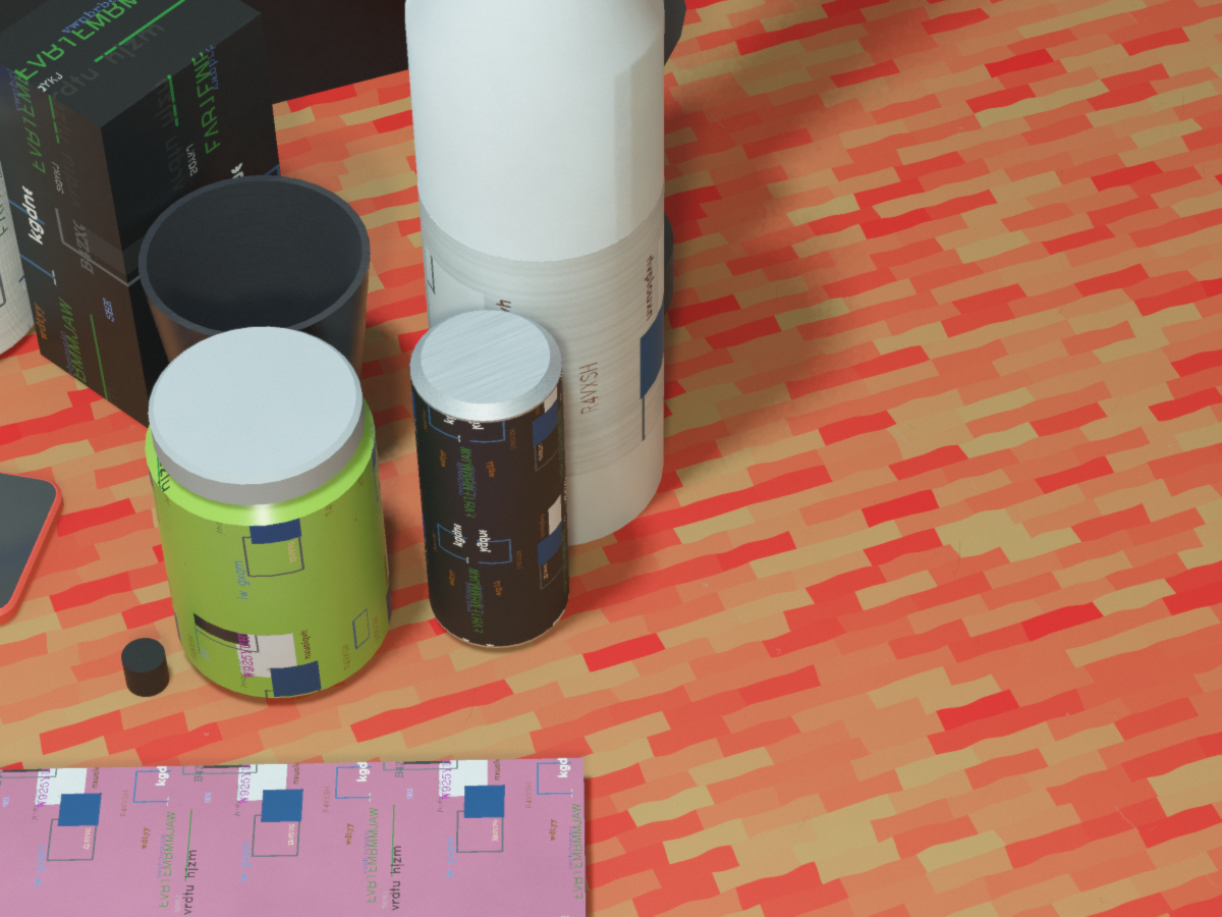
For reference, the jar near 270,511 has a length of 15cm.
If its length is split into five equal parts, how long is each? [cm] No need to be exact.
3cm.
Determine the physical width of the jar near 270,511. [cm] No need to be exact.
About 9cm.
